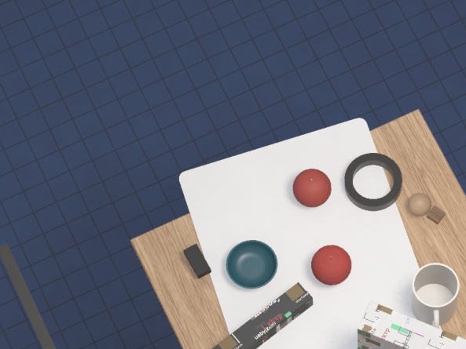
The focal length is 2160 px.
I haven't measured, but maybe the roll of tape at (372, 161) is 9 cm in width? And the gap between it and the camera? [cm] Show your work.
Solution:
Real span ≈ 10.5 cm
Edge pixels: (344, 181), (401, 181)
Apparent span = 401 − 344 = 57 px
Depth = focal length × real span / apparent span = 2160 × 10.5 / 57 = 397.9 cm
